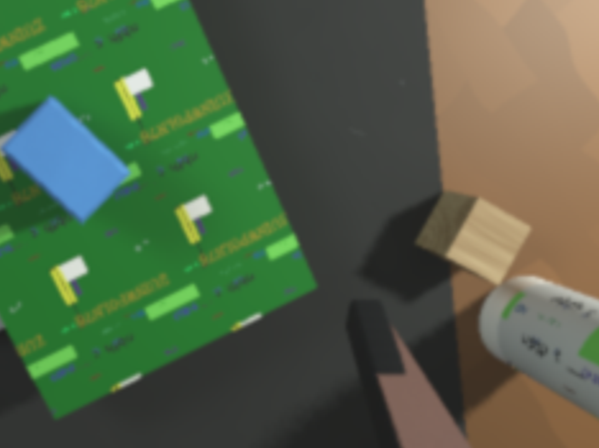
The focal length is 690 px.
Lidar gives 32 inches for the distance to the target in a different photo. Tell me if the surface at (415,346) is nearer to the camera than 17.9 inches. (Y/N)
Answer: Y
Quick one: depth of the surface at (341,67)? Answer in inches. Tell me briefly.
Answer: I'd estimate 12.4 inches.
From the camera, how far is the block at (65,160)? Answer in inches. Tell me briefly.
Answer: Around 8.6 inches.
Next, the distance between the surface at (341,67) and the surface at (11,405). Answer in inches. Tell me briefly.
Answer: About 8.3 inches.
